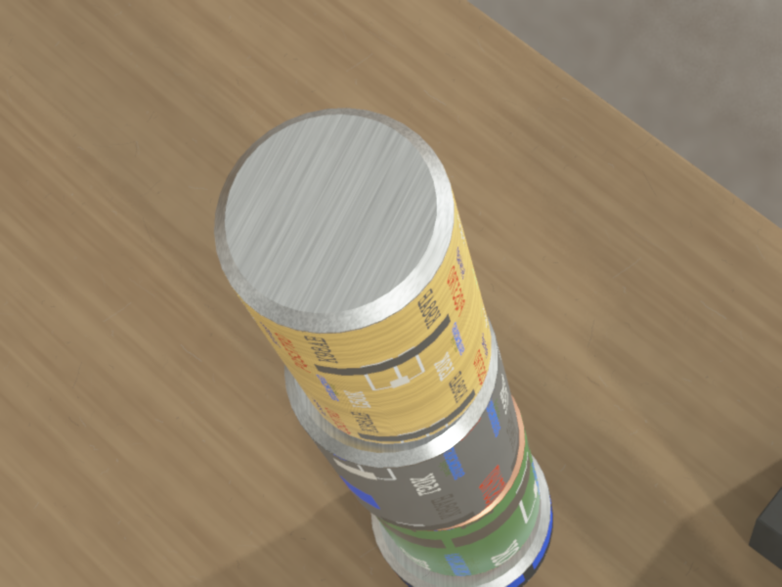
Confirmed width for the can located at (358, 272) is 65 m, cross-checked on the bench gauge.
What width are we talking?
That 65 m doesn't fit this picture. I'd estimate 65 millimeters.

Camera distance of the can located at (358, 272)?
Approx. 415 millimeters.

